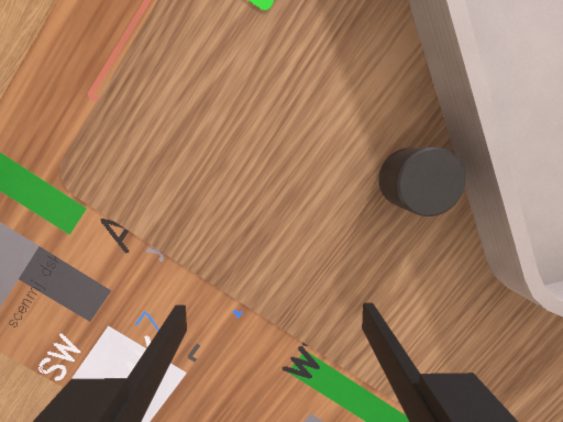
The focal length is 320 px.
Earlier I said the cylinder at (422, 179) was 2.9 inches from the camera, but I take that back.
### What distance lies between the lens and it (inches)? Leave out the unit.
5.5

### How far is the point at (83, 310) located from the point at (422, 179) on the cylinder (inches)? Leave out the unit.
7.3

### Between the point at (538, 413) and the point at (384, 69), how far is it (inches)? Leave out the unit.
8.8

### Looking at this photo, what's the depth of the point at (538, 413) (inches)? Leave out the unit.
7.7

